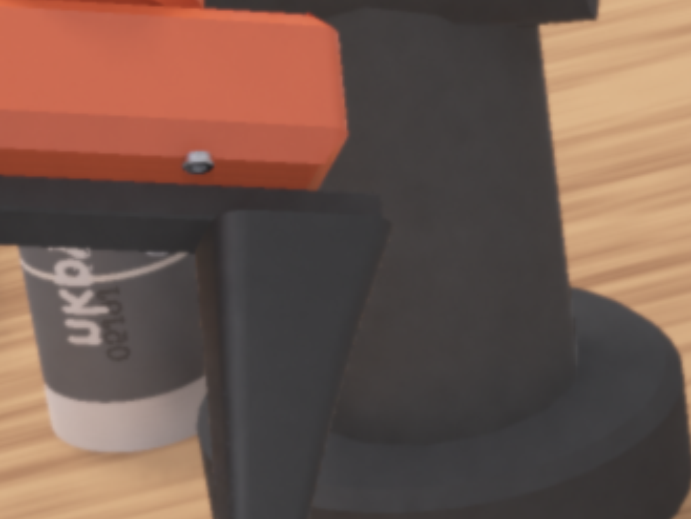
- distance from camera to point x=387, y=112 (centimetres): 75.3
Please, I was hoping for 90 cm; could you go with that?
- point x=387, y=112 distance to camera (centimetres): 75.3
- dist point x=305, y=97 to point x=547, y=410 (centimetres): 31.5
